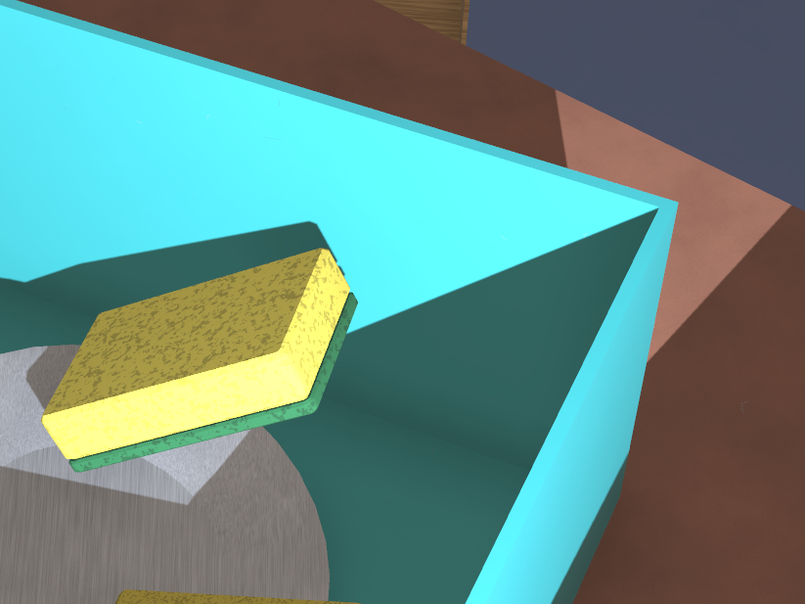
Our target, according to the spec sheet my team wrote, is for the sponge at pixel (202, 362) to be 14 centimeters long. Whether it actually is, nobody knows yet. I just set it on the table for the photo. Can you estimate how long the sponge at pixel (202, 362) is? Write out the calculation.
Distance from the camera ≈ 75.7 cm
Endpoints: (45, 410), (351, 319)
Size in pixels = √((351 - 45)² + (410 - 319)²) = 319 px
Focal length ≈ 1970 px
Real size = distance from the camera × size in pixels / focal length = 75.7 × 319 / 1970 = 12.3 cm
